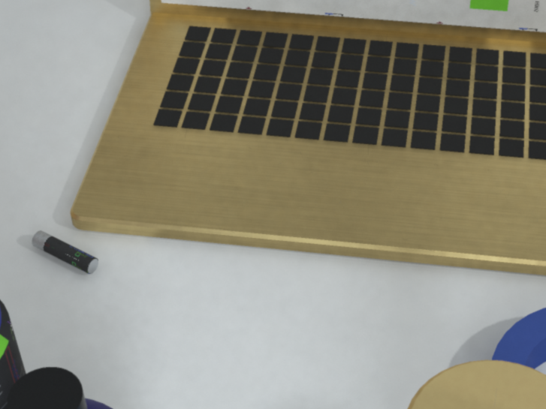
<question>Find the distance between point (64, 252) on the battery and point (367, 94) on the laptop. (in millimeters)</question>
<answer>234 millimetres</answer>
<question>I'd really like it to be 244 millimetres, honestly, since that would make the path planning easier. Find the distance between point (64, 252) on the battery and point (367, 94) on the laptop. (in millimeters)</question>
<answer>234 millimetres</answer>
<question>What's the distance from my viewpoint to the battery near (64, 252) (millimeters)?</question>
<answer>715 millimetres</answer>
